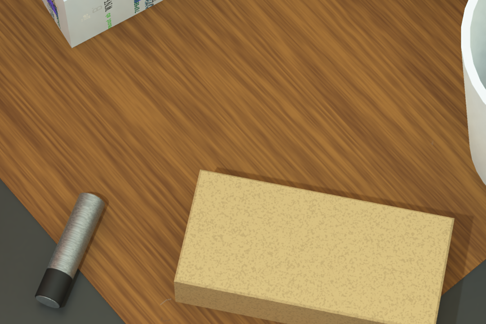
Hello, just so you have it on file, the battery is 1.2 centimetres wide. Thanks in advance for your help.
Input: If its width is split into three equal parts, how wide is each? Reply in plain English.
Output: It works out to 0.4 centimetres.
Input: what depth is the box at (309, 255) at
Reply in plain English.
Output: The distance from the camera to the box at (309, 255) is 81.4 centimetres.
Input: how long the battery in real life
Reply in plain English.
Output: The true length of the battery, not its pixel size, is 5.3 centimetres.
